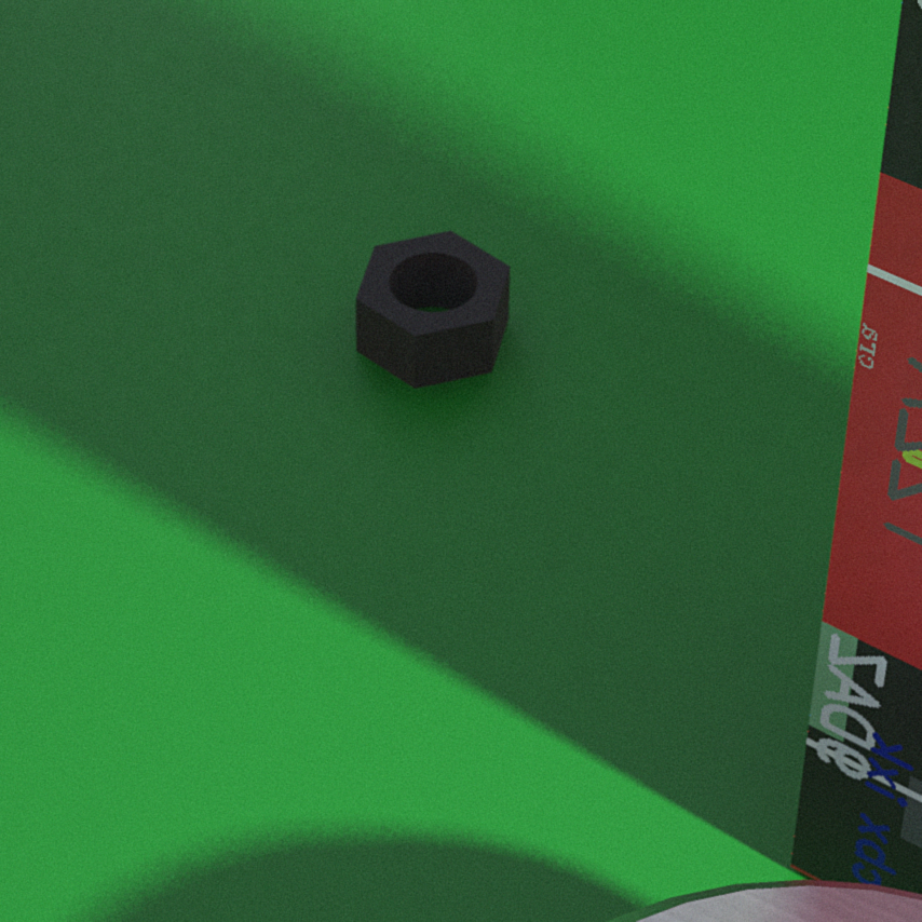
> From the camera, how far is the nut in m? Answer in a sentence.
It's roughly 0.483 meters from the lens.
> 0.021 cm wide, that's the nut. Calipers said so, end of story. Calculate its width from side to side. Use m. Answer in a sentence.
Roughly 0.021 meters. The 0.021 cm figure must have the wrong number or unit.
